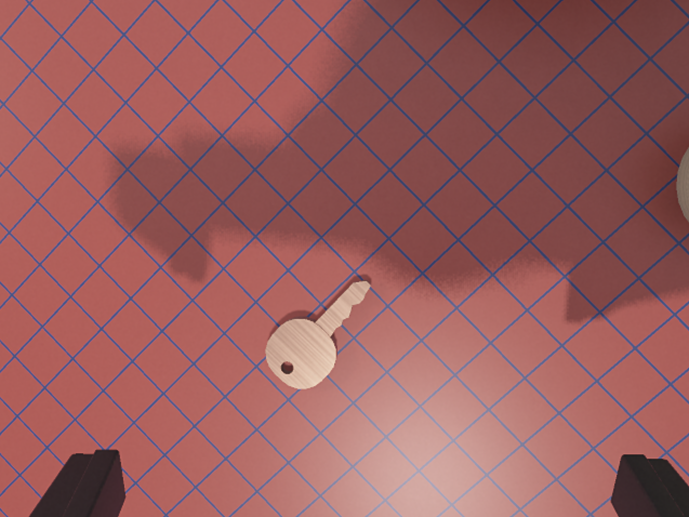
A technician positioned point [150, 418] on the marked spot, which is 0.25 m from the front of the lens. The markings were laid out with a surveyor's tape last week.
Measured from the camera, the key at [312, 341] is 0.23 m away.
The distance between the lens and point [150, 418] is 0.25 m.
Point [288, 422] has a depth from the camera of 0.24 m.
